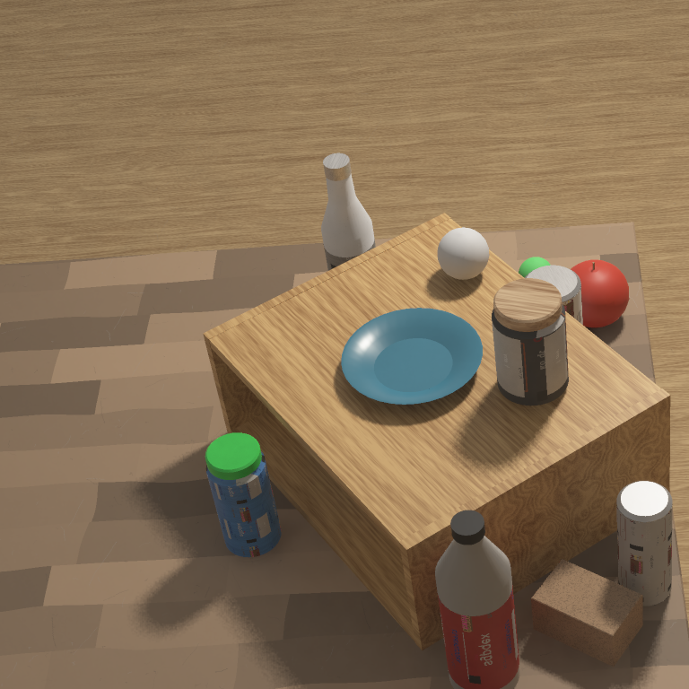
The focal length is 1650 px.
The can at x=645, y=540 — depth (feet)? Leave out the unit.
5.2
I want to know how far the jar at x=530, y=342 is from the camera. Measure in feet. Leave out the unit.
5.2
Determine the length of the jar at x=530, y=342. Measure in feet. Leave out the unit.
0.4
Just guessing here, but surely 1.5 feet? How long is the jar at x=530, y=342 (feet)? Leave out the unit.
0.4
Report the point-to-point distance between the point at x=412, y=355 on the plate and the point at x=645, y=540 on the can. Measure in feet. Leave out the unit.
1.1
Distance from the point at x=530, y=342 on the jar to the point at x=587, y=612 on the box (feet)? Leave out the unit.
0.9
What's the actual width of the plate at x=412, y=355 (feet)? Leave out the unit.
0.5
